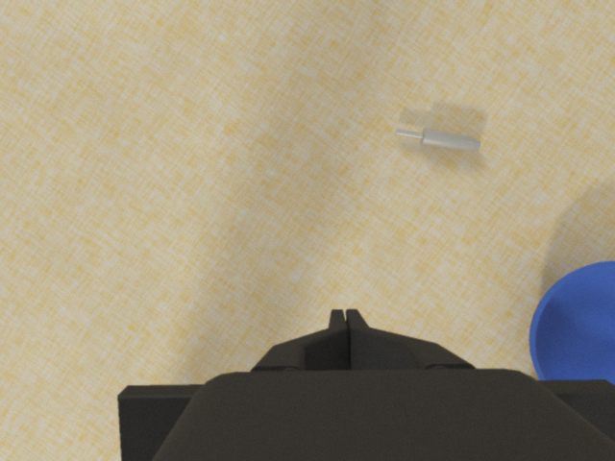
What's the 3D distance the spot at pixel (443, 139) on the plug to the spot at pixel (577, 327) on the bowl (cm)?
15.2 cm
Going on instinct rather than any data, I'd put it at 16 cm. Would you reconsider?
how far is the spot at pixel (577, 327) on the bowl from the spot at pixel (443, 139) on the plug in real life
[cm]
15.2 cm
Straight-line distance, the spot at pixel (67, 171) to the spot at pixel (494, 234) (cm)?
28.9 cm
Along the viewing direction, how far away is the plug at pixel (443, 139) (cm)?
24.1 cm
